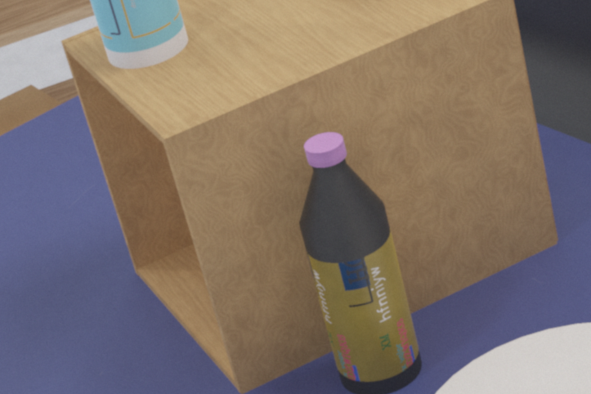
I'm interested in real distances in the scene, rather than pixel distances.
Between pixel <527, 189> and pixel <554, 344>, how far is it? It comes to 0.17 meters.
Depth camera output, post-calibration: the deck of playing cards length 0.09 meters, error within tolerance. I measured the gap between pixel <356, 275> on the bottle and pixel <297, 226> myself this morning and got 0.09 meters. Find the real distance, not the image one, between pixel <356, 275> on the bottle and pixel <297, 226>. It's 0.09 meters, as stated.
